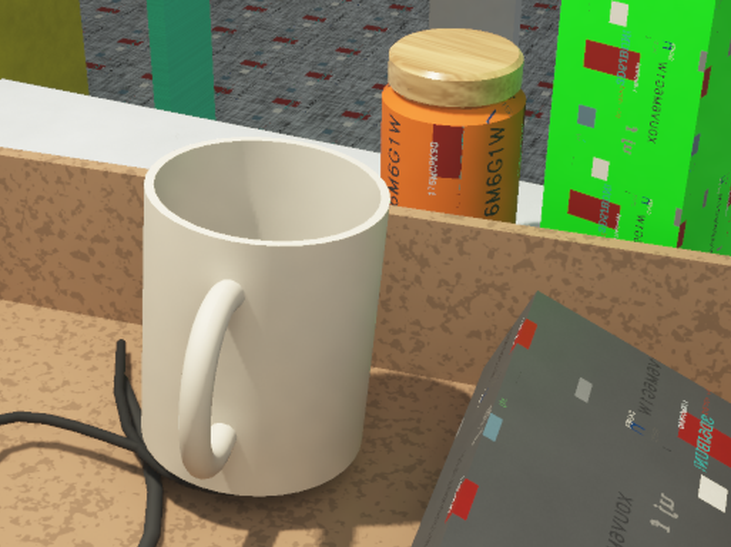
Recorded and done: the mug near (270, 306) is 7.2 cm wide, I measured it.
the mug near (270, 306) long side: 11.6 cm
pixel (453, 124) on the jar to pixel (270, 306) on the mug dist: 14.5 cm
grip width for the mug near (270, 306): 7.2 cm
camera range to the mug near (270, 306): 39.4 cm
